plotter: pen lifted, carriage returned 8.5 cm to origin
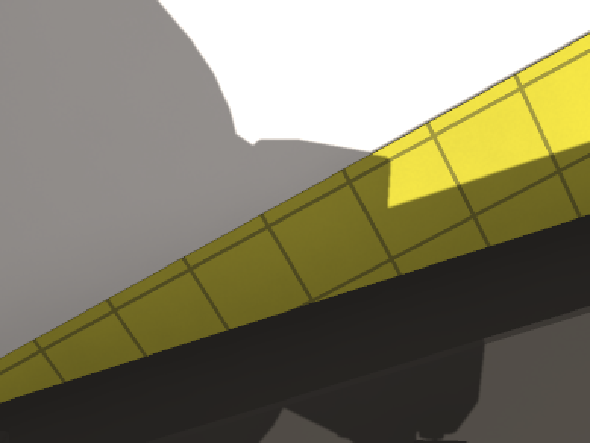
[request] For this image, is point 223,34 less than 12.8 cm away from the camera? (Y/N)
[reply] N
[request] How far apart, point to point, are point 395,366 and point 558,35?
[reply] 8.9 cm
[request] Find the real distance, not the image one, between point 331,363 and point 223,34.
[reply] 7.9 cm
